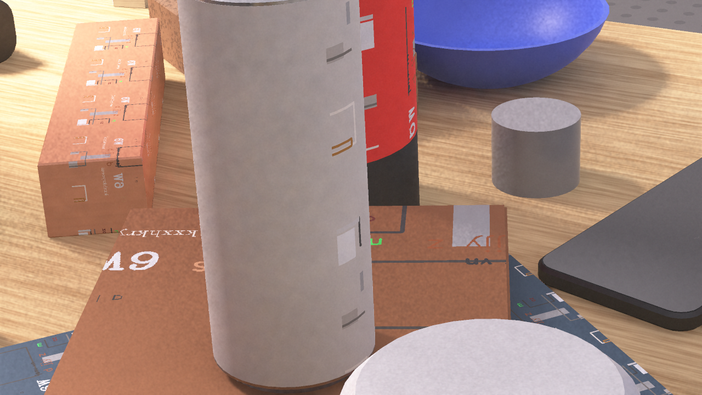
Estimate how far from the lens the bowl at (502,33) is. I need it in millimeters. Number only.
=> 870
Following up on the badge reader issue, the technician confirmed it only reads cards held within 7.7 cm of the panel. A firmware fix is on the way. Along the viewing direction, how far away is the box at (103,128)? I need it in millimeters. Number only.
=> 694
